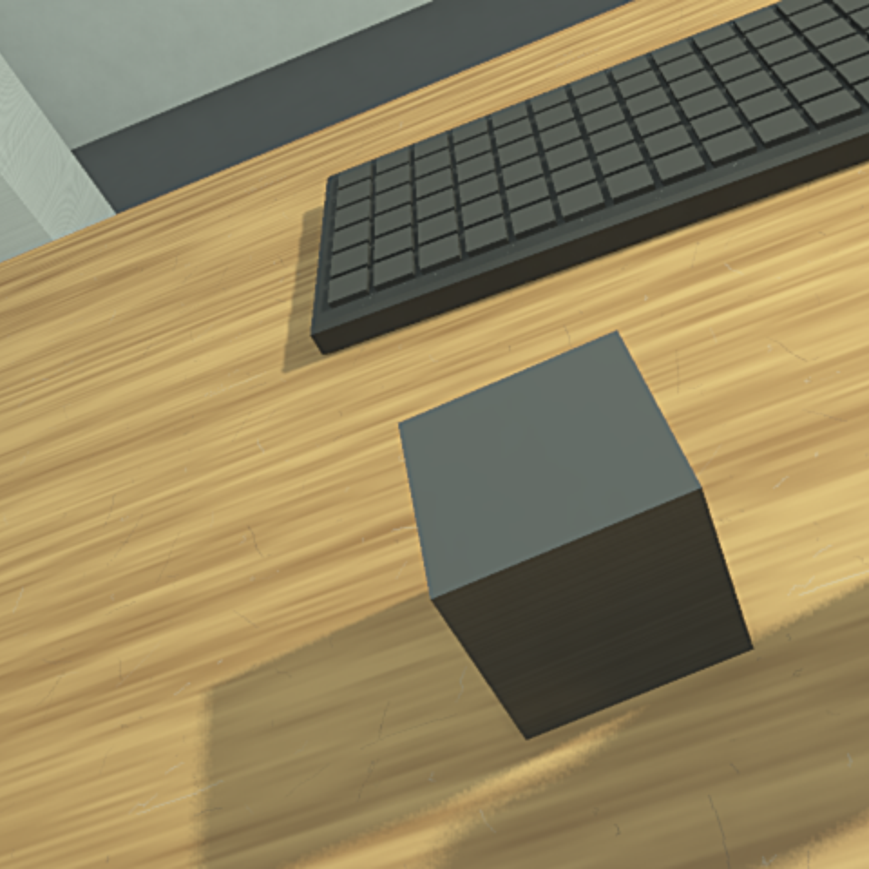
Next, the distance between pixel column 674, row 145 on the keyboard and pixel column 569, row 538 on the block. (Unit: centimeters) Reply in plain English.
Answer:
From pixel column 674, row 145 on the keyboard to pixel column 569, row 538 on the block it is 22.3 centimeters.
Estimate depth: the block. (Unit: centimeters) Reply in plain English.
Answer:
Seen from the camera, the block lies at a depth of 18.7 centimeters.
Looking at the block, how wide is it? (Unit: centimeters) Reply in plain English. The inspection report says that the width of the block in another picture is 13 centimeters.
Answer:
The block measures 5.7 centimeters across.
